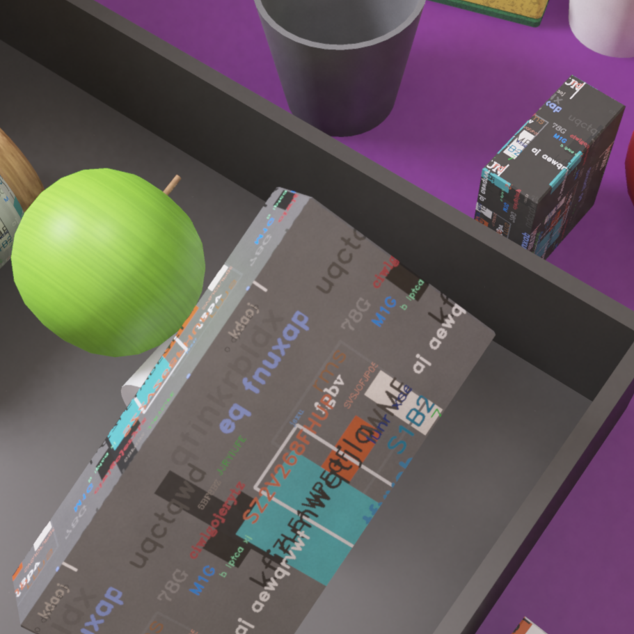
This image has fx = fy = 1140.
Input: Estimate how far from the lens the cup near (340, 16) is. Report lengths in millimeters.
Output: About 608 mm.
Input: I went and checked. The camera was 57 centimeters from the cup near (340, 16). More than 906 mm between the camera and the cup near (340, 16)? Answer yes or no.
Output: no
